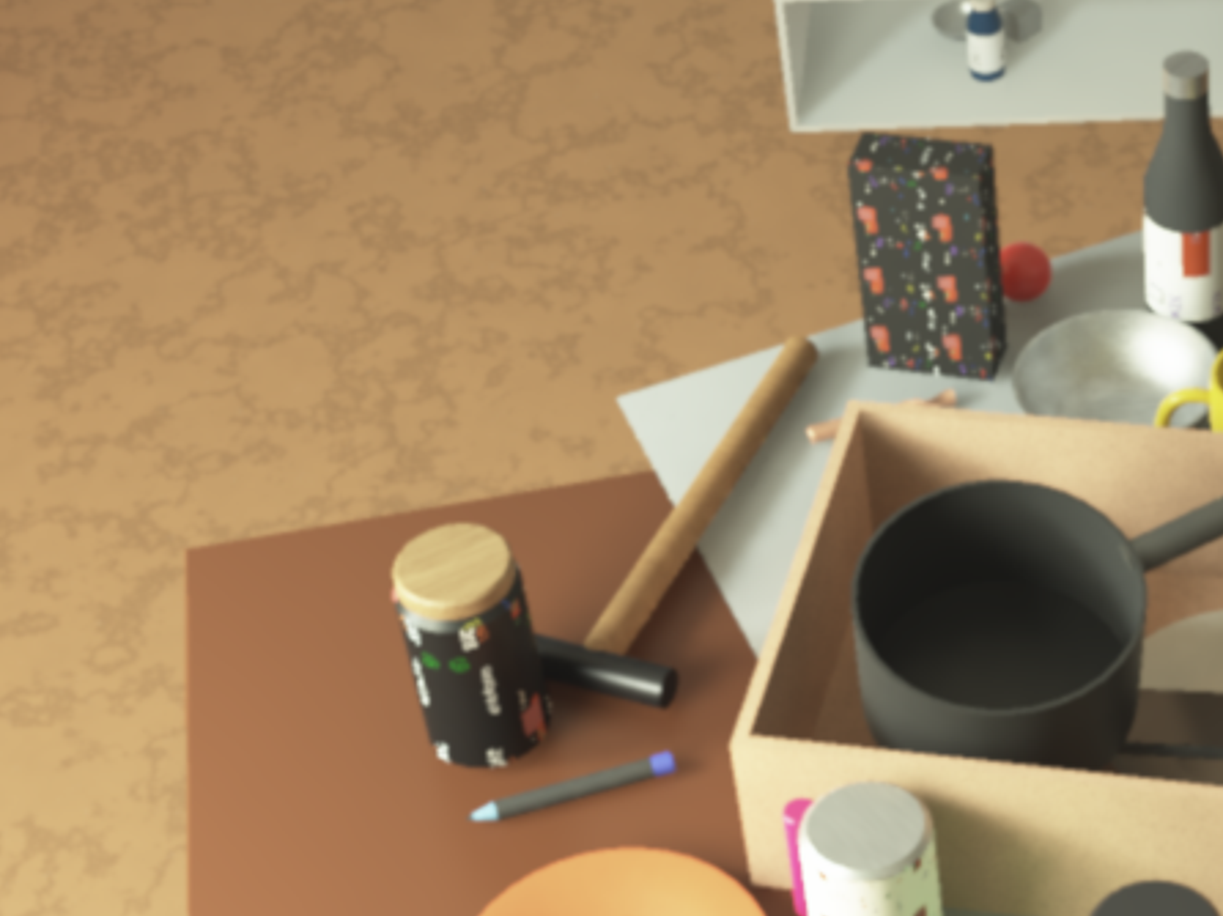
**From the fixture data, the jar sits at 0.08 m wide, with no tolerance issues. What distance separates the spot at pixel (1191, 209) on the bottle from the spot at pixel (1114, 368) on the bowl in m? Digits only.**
0.14

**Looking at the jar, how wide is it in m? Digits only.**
0.08

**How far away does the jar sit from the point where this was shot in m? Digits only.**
2.08

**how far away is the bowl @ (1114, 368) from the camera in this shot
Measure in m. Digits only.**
2.39

